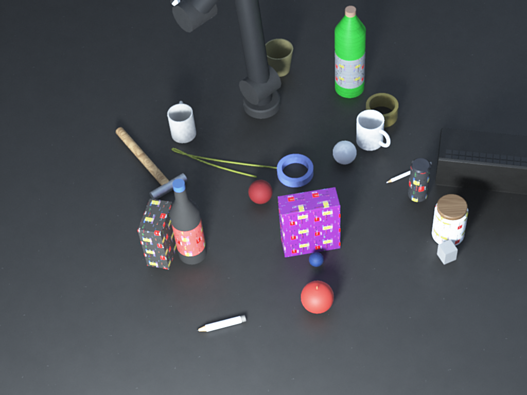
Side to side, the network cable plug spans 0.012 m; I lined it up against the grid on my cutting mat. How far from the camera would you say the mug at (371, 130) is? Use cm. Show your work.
Actual size ≈ 7.9 cm
Opposite edges: (356, 133), (383, 126)
Size in the image = √((383 - 356)² + (133 - 126)²) = 28 px
Focal length ≈ 990 px
Distance = focal length · actual size / size in the image = 990 · 7.9 / 28 = 279.3 cm
